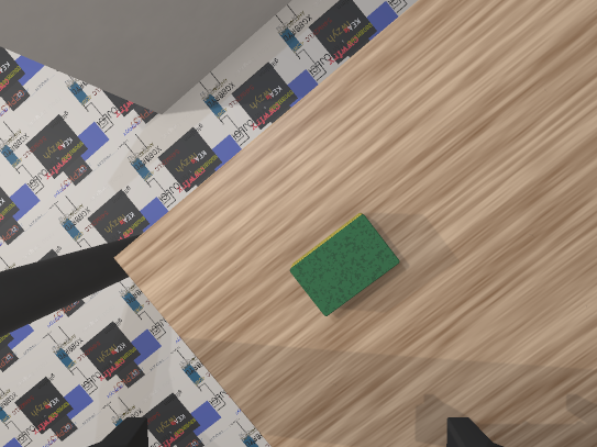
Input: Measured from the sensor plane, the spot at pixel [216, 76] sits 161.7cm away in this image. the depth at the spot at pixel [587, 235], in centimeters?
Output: Roughly 57.8cm
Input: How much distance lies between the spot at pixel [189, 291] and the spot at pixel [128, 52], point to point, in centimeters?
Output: Roughly 80.7cm
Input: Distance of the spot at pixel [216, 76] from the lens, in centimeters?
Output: 161.7cm
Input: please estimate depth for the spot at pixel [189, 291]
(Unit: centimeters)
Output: Roughly 62cm
